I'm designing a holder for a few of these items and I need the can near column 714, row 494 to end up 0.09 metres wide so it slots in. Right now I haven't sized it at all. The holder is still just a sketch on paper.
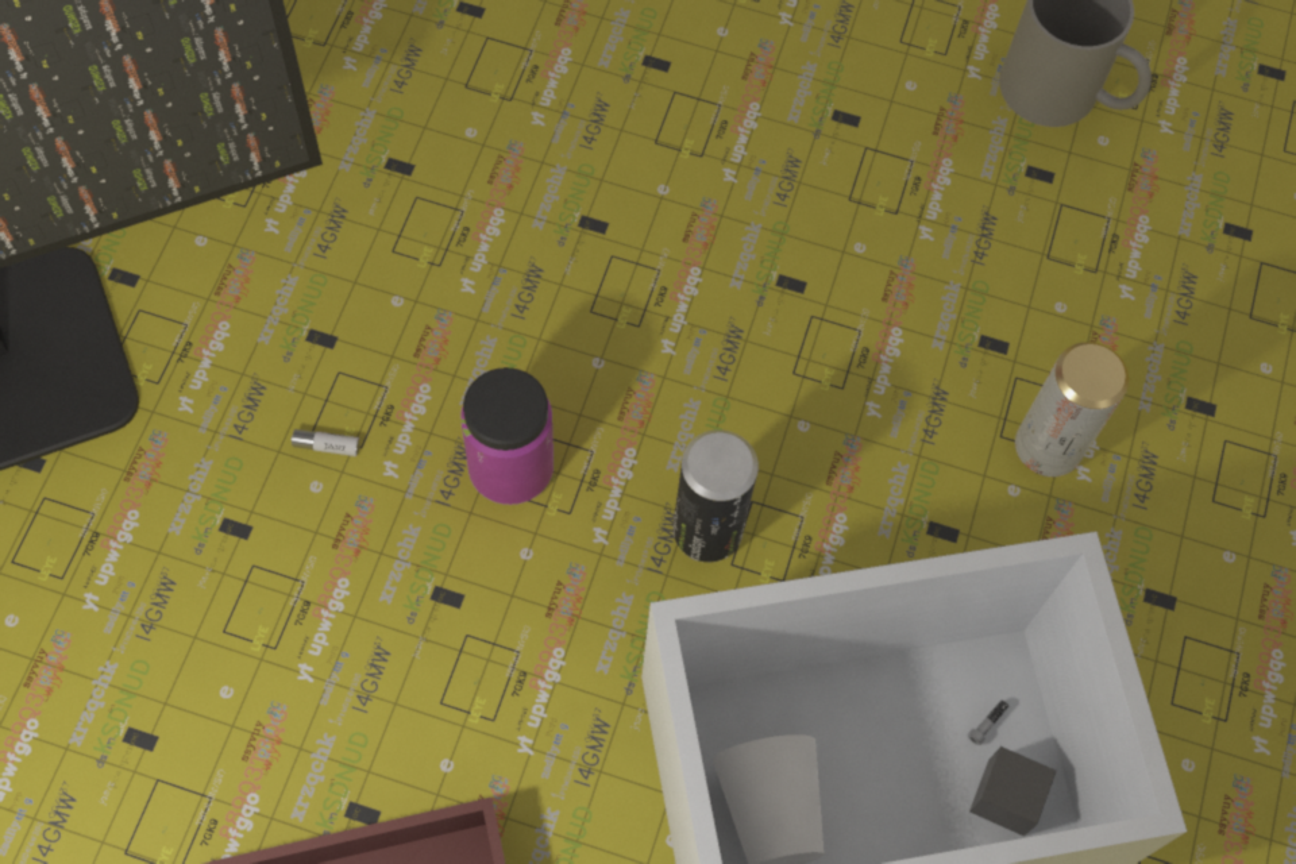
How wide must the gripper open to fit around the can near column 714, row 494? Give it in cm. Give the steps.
Depth ≈ 122.0 cm
Edges: (678, 488), (749, 504)
Apparent size = sqrt((749 - 678)^2 + (504 - 488)^2) = 73 px
Focal length ≈ 1750 px
Actual size = depth * apparent size / focal length = 122.0 * 73 / 1750 = 5.1 cm
